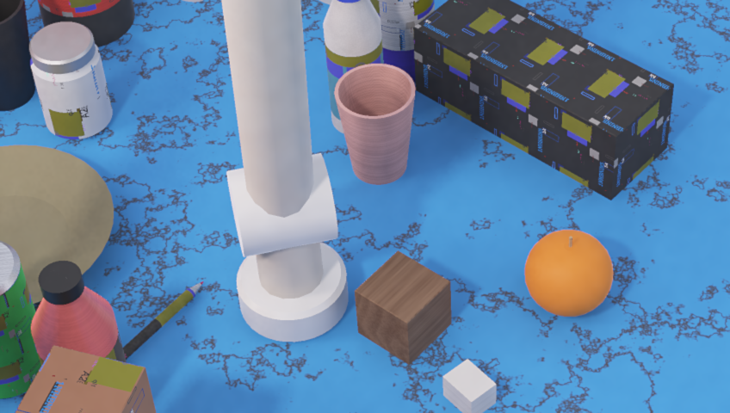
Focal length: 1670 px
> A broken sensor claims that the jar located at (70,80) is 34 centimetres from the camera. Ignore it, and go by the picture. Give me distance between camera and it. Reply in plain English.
Close to 144 centimetres.
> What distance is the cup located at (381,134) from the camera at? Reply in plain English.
Roughly 139 centimetres.
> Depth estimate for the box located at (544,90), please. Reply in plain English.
Maybe 140 centimetres.
